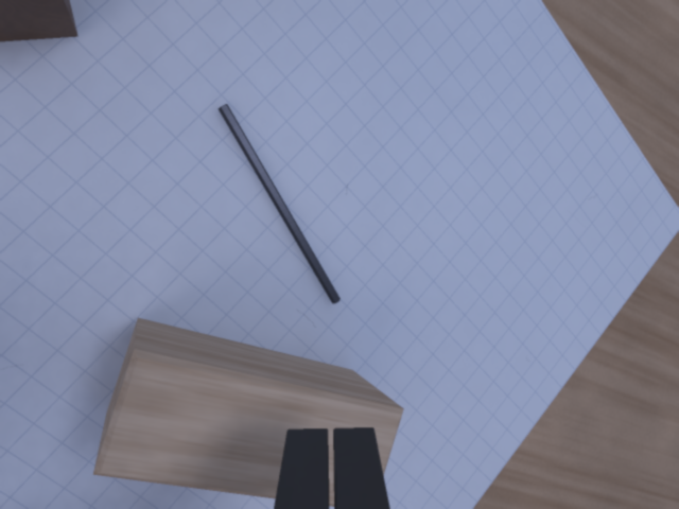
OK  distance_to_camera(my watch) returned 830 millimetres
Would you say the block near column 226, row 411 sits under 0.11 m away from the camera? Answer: No
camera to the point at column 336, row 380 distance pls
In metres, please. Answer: 0.164
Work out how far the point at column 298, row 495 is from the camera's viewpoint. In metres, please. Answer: 0.091
